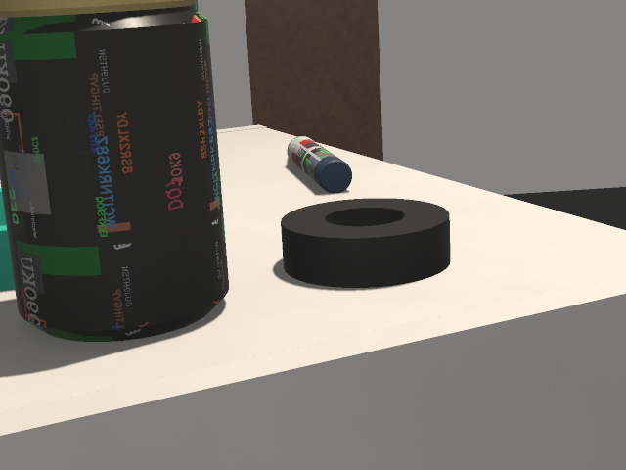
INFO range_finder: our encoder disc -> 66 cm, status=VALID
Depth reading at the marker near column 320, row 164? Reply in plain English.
Maybe 53.2 cm.
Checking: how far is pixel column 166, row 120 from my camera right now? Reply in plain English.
It's about 31.4 cm away.
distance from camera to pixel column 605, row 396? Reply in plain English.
Pixel column 605, row 396 sits about 35.2 cm away.
